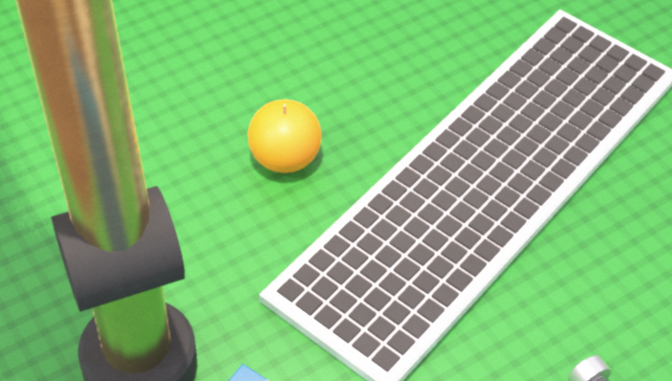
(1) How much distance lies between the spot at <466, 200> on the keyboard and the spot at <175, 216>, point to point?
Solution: 24.5cm
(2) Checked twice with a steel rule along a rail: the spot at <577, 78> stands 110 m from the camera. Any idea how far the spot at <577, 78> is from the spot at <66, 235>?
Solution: 53.7cm
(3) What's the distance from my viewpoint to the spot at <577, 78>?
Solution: 110 m can't be right. It looks like about 110.1cm.
